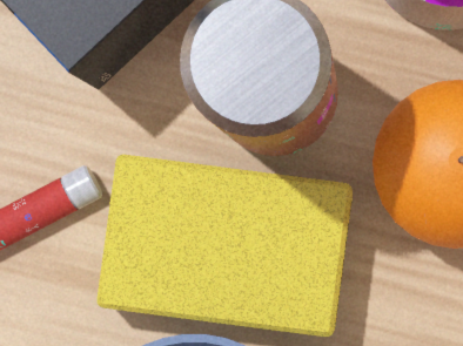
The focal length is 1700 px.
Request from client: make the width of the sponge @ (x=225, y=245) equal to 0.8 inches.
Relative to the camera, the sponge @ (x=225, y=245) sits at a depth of 27.1 inches.
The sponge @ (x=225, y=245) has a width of 2.5 inches.
